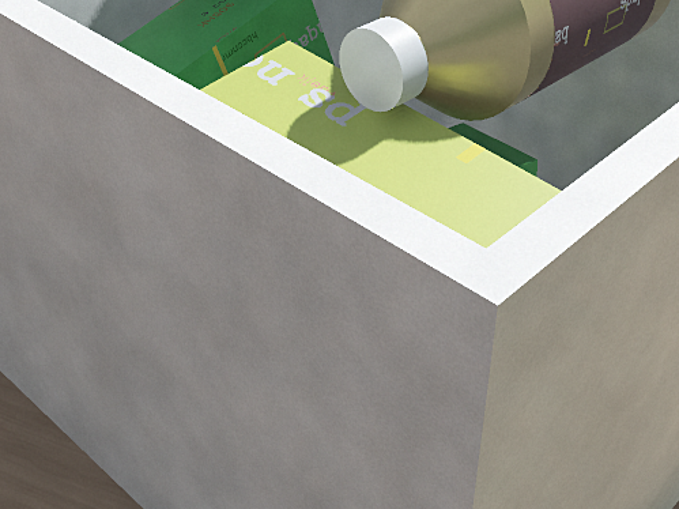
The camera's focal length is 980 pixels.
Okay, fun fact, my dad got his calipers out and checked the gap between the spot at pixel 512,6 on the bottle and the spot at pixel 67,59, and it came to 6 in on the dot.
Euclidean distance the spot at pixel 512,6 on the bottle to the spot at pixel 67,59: 6 in
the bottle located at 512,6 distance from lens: 13.1 in
